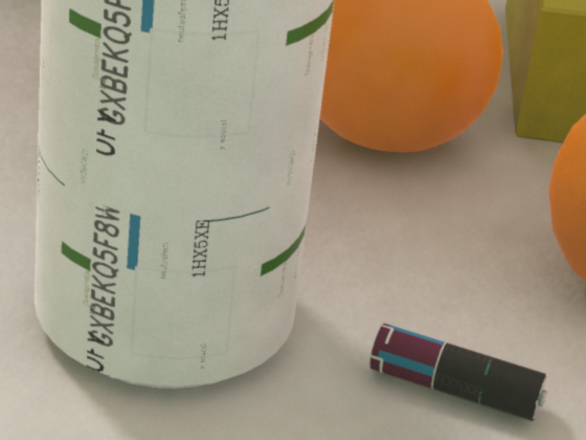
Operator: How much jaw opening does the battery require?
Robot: Approximately 14 millimetres.
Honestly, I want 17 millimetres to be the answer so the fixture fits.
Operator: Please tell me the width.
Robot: I'd estimate 14 millimetres.
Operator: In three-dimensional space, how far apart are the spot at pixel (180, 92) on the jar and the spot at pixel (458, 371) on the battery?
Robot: Roughly 126 millimetres.
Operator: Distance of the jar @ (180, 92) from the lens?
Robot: 396 millimetres, roughly.
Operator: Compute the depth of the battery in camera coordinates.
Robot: About 448 millimetres from the camera.
